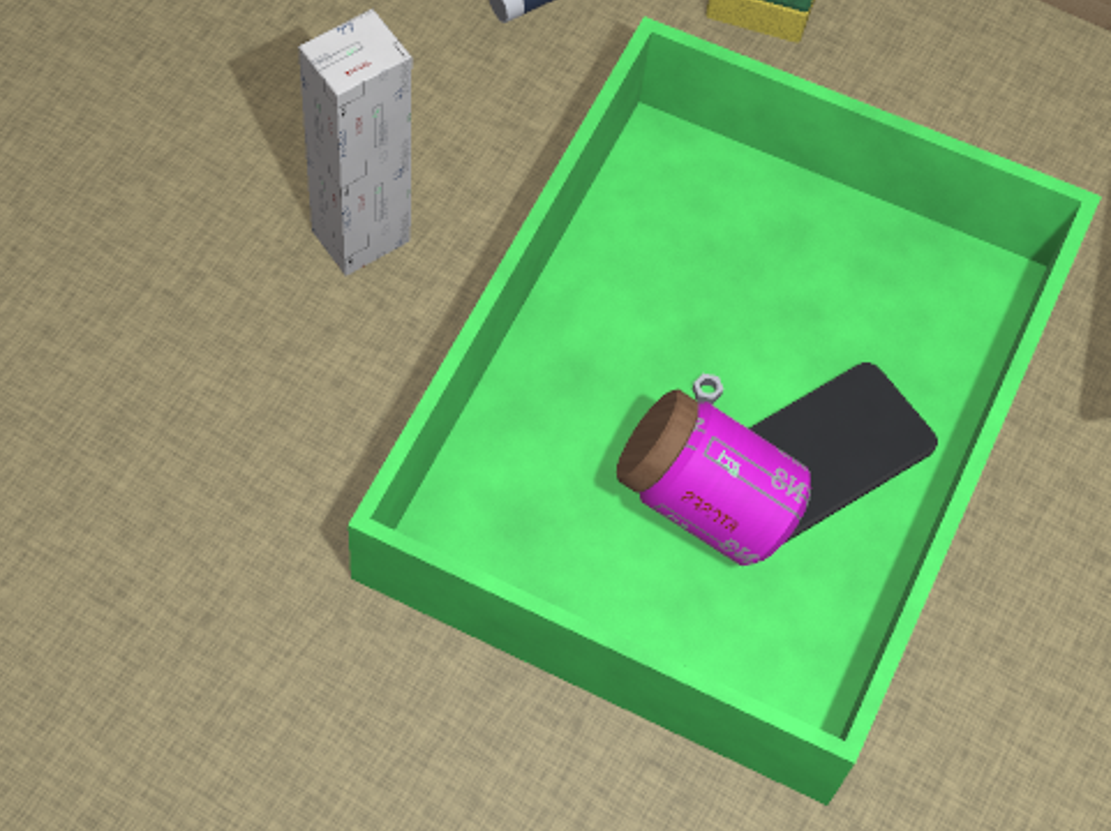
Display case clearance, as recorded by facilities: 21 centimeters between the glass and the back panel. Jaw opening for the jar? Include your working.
Depth ≈ 110.7 cm
Endpoints: (681, 528), (747, 430)
Apparent span = √((747 − 681)² + (528 − 430)²) = 118 px
Focal length ≈ 1980 px
Physical span = depth × apparent span / focal length = 110.7 × 118 / 1980 = 6.6 cm
